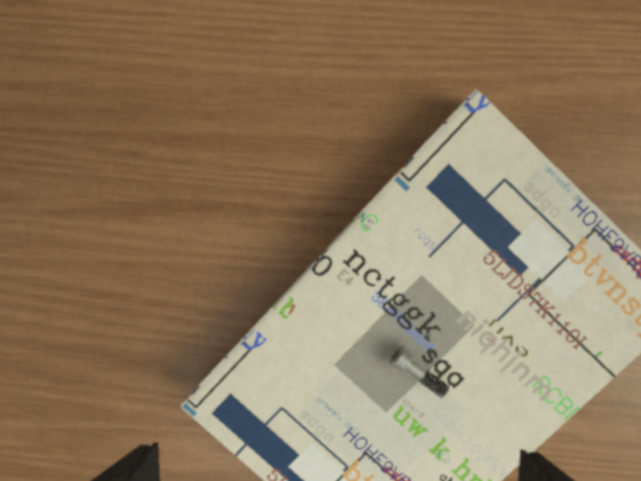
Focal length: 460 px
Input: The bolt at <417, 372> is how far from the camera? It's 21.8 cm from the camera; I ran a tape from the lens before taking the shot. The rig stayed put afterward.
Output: 21.8 cm
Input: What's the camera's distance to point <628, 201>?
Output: 23.9 cm
